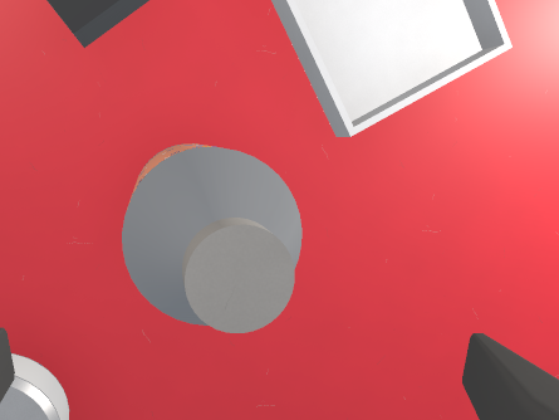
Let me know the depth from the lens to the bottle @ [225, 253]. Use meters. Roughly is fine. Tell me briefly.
It's 0.14m away.
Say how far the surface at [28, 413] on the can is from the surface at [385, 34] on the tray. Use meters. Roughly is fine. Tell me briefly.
It comes to 0.31m.
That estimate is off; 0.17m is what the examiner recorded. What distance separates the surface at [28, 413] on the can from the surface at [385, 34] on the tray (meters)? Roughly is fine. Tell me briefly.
The stated value is 0.17m.
